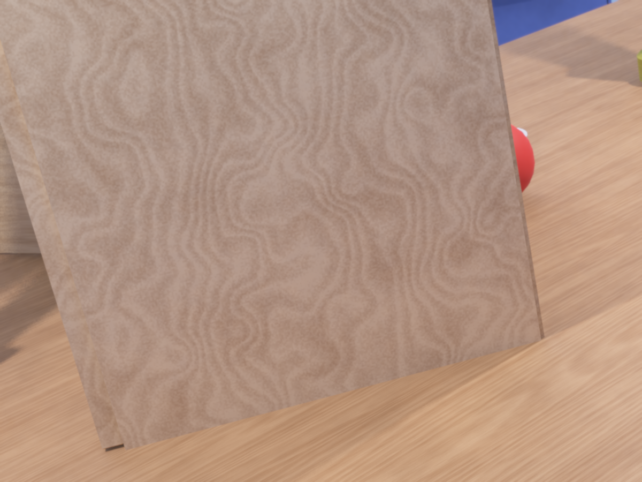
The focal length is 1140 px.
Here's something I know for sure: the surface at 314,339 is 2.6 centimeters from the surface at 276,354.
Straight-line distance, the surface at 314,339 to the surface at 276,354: 2.6 centimeters.
